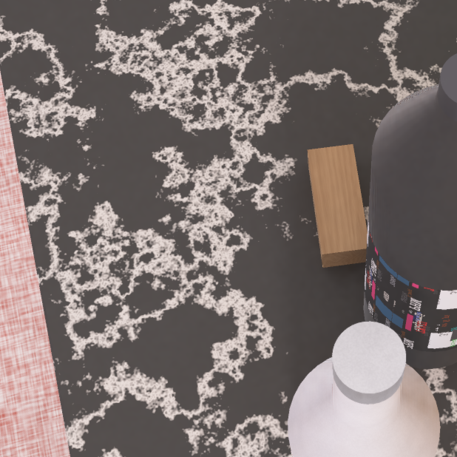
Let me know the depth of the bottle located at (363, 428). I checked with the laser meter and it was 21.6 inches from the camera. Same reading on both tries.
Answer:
21.6 inches.
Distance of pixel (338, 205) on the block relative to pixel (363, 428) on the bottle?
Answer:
~13.3 inches.
